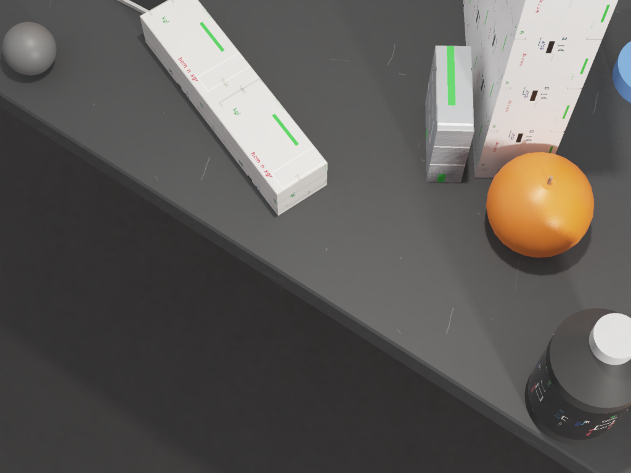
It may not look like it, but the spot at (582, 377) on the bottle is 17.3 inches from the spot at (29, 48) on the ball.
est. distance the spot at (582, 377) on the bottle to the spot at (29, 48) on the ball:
17.3 inches.
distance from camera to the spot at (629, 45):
34 inches.
